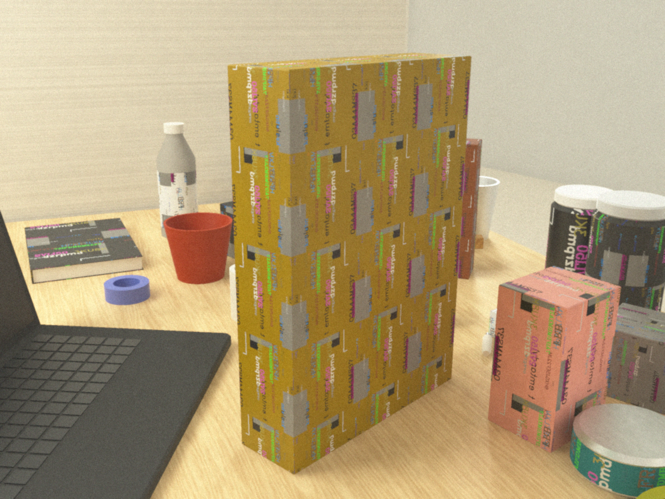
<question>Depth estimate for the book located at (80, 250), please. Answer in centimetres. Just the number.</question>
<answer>101.5</answer>
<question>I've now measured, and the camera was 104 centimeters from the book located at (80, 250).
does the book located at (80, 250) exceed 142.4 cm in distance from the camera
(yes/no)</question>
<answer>No.</answer>
